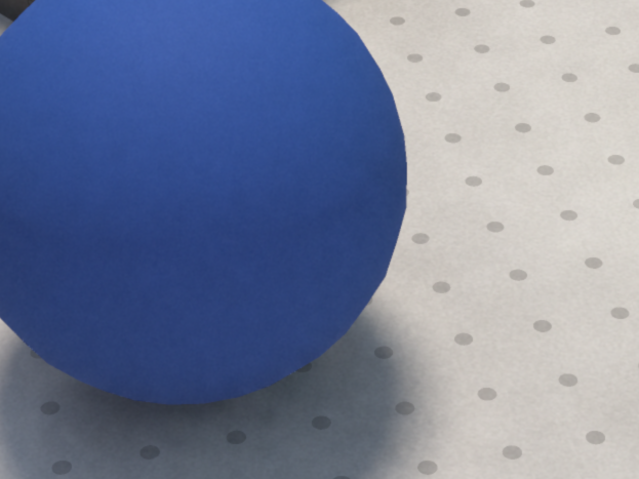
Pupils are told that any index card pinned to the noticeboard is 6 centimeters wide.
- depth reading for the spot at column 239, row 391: 31 centimeters
